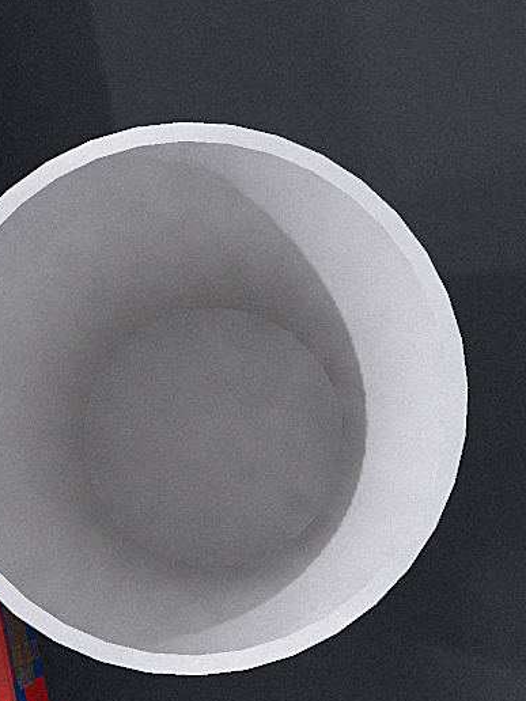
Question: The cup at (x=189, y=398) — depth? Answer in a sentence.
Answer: The distance between the lens and the cup at (x=189, y=398) is 34 cm.

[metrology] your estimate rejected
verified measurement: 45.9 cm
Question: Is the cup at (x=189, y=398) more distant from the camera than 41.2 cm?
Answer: yep

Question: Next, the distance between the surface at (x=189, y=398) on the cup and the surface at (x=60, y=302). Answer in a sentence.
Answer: The direct distance between the surface at (x=189, y=398) on the cup and the surface at (x=60, y=302) works out to 6.9 cm.

